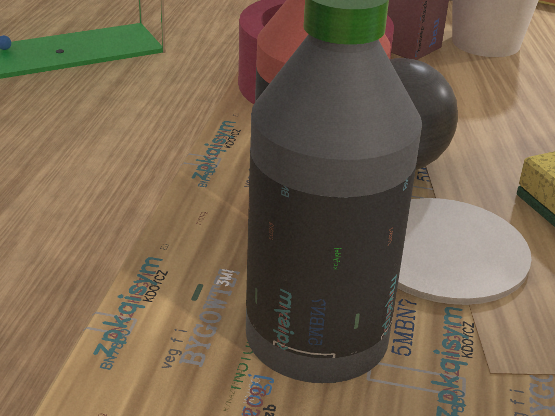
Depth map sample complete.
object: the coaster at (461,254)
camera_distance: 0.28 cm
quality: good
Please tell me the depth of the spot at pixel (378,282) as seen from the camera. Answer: Close to 34.9 cm.
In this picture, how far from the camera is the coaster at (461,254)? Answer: Roughly 44.5 cm. The 0.28 cm figure must have the wrong number or unit.
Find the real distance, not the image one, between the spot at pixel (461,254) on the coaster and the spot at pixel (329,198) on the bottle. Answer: roughly 15.1 cm
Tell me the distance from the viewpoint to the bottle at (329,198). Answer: I'd say 31.8 cm.
